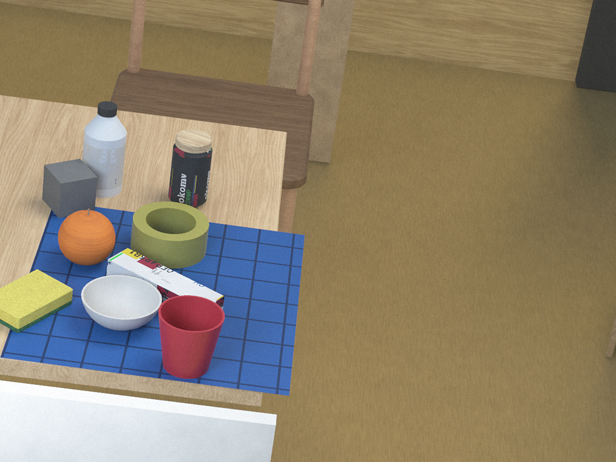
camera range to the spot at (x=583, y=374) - 13ft.
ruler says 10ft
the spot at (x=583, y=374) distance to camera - 10ft.
